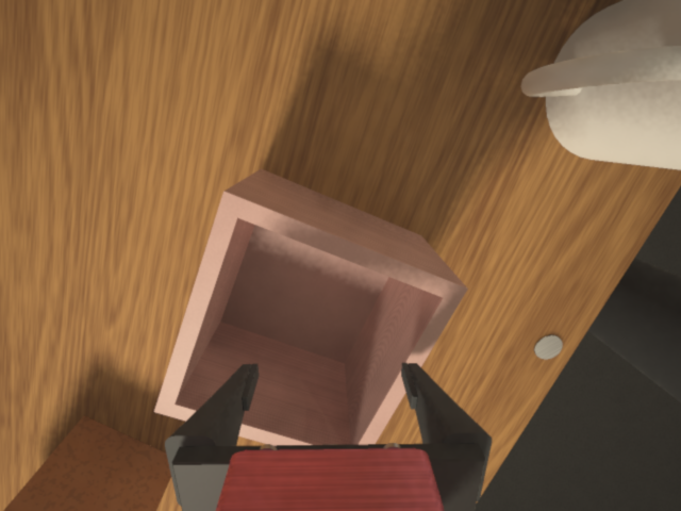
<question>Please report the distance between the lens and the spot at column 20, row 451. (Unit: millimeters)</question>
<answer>Its depth is about 266 millimetres.</answer>
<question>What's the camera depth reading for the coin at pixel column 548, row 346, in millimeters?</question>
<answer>The coin at pixel column 548, row 346 sits about 248 millimetres away.</answer>
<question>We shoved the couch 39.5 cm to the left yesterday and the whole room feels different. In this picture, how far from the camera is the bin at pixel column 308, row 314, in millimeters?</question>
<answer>Its depth is about 231 millimetres.</answer>
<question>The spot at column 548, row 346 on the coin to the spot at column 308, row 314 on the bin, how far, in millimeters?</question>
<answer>roughly 172 millimetres</answer>
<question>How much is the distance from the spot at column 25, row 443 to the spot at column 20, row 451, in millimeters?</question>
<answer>Approximately 10 millimetres.</answer>
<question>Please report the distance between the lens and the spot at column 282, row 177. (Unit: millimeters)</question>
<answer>203 millimetres, roughly.</answer>
